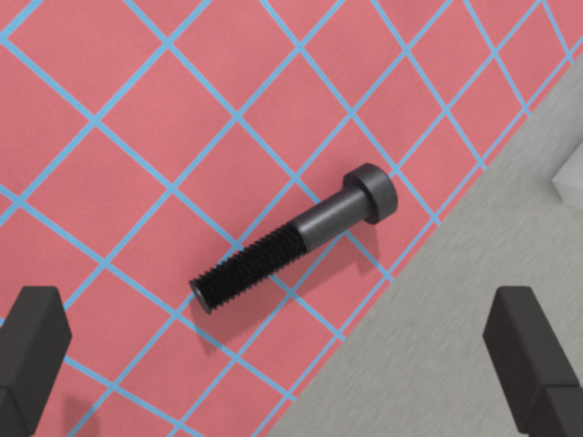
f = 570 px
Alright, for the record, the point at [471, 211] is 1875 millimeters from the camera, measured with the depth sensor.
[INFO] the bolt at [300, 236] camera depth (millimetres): 234
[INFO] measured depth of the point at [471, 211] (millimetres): 1875
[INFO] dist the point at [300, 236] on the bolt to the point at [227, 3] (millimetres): 94
